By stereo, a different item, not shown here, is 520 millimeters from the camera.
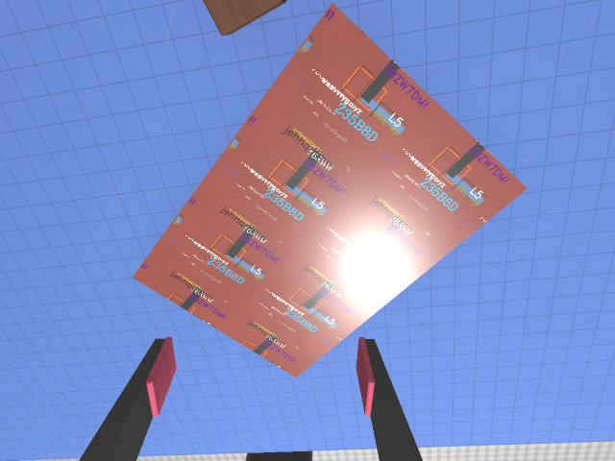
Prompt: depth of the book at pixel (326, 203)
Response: 243 millimeters

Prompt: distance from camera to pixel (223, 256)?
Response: 268 millimeters

